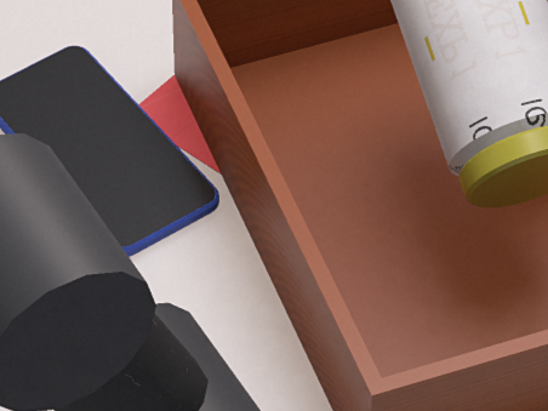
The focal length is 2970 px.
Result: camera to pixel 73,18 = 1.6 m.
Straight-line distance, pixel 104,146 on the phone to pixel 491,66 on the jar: 0.23 m.
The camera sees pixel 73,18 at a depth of 1.6 m.
